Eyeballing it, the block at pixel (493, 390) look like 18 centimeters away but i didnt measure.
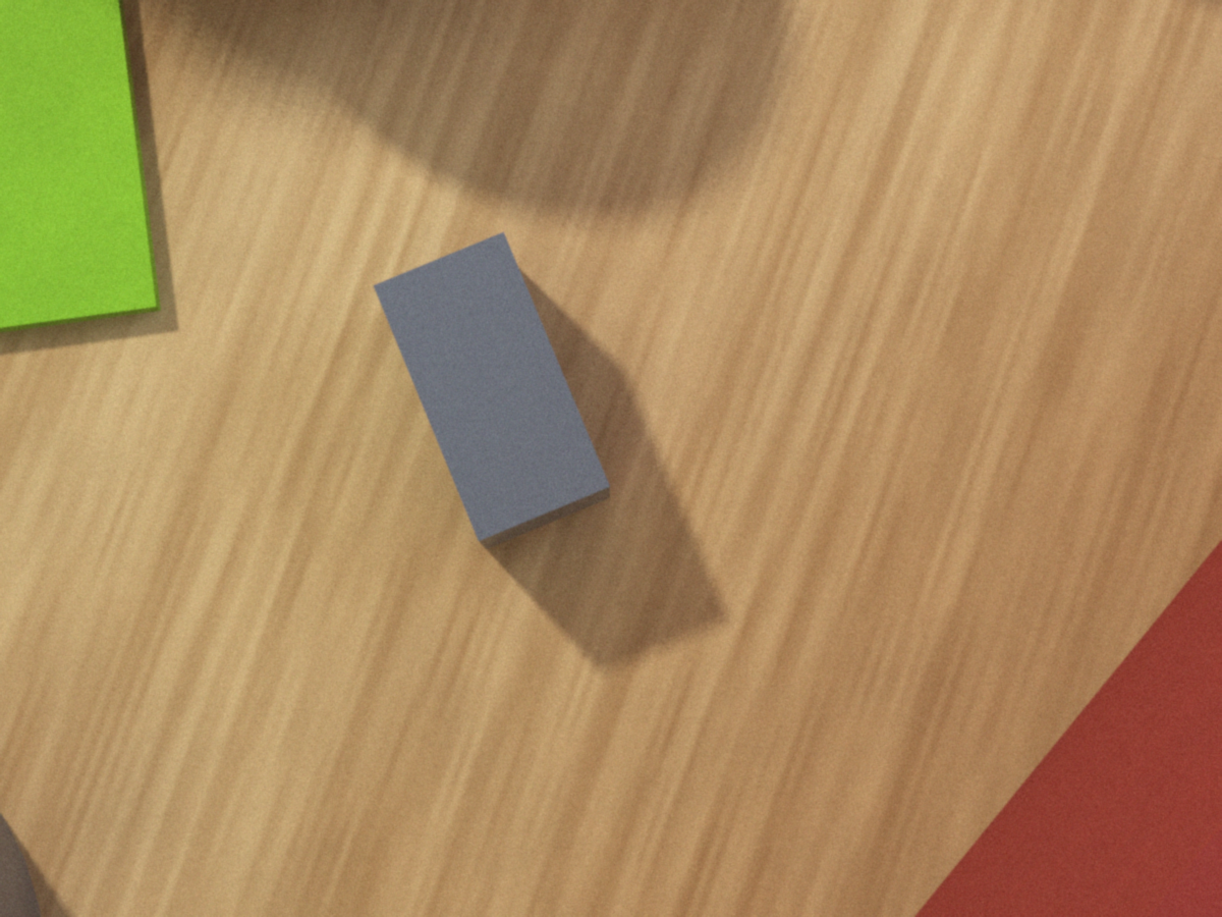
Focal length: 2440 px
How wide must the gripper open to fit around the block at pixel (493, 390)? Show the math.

Distance ≈ 36.0 cm
Edges: (427, 418), (558, 364)
Span in the image = √((558 - 427)² + (418 - 364)²) = 142 px
Actual span = distance × span in the image / focal length = 36.0 × 142 / 2440 = 2.1 cm
